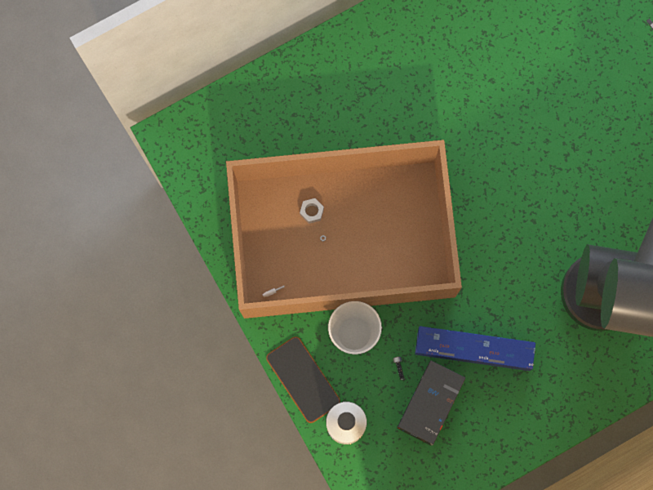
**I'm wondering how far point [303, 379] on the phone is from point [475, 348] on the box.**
0.31 m

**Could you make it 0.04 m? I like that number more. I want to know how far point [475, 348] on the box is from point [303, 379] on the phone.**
0.31 m

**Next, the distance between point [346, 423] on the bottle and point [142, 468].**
0.89 m

